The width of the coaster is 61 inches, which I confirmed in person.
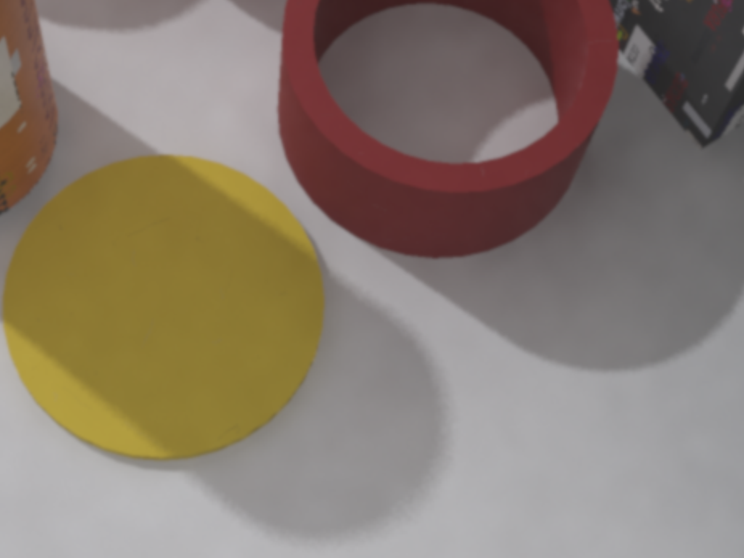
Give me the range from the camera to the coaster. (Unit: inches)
19.3 inches.
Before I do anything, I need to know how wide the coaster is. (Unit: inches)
It looks closer to 3.6 inches, so I'd double-check that 61 inches.
